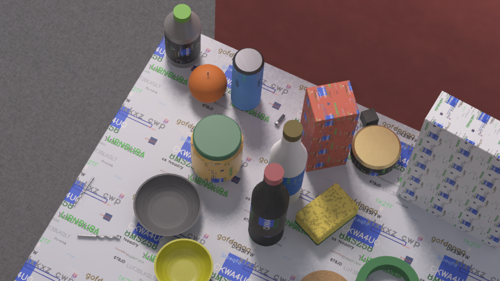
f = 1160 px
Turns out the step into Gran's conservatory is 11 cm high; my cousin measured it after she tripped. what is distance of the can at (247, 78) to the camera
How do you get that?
Actual size ≈ 5.1 cm
Opposite edges: (232, 78), (262, 80)
Apparent size = √((262 - 232)² + (80 - 78)²) = 30 px
Depth = focal length · actual size / apparent size = 1160 · 5.1 / 30 = 197.2 cm
